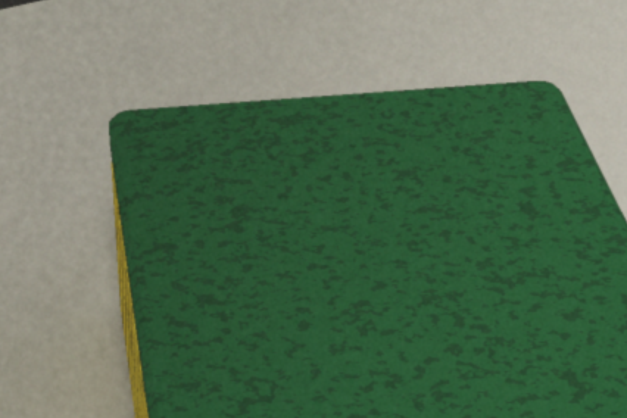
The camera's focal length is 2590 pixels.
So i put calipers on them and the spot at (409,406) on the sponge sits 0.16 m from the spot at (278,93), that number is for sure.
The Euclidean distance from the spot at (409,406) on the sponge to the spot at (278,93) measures 0.16 m.
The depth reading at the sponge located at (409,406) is 0.302 m.
